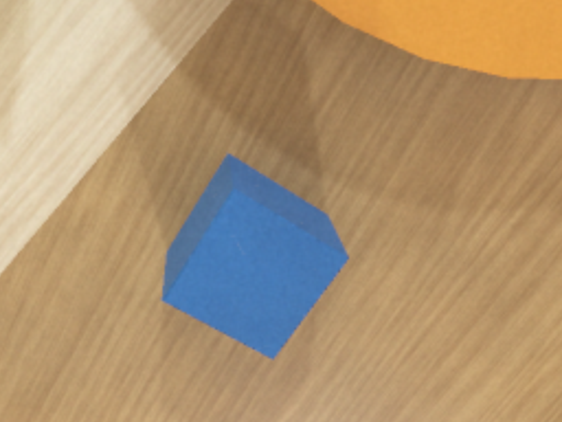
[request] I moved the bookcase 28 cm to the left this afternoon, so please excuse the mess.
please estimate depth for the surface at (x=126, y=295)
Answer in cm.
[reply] 18.9
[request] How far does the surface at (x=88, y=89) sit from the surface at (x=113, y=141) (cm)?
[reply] 1.3
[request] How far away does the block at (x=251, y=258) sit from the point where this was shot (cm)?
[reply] 15.6
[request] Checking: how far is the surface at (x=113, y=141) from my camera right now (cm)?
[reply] 17.6
